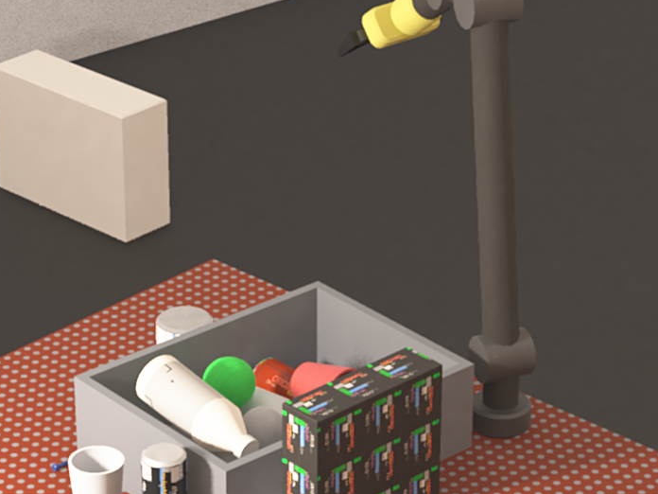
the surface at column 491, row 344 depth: 339 cm
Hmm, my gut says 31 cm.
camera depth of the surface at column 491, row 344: 339 cm
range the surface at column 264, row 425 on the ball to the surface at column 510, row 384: 36 cm
